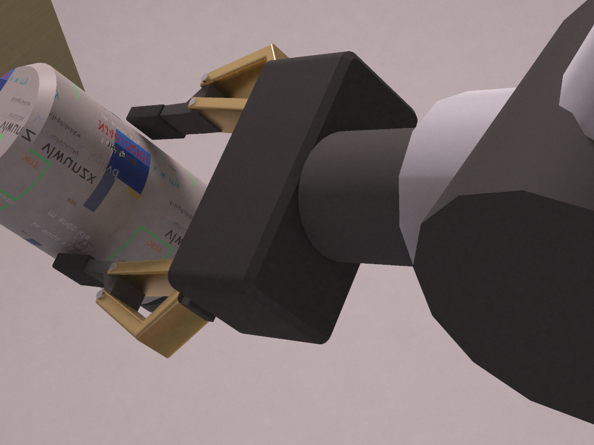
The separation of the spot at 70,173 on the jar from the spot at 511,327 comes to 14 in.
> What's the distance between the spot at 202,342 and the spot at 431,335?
21.5 in
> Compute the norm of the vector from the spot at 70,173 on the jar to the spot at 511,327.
14 in
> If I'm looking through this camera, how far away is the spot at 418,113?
130.5 in
